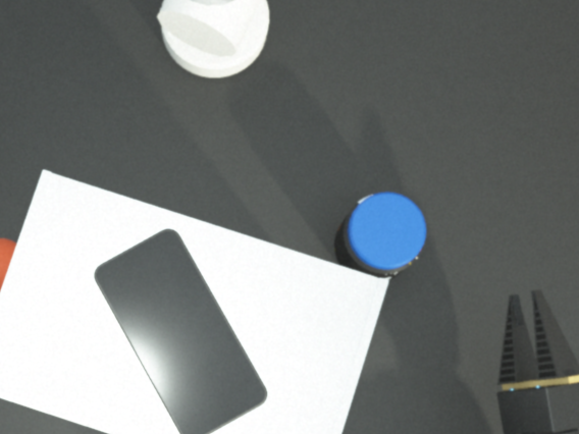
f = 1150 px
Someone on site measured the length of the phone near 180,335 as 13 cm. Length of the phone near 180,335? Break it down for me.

Physical size ≈ 13.0 cm (from the question)
Answer: 13.0 cm
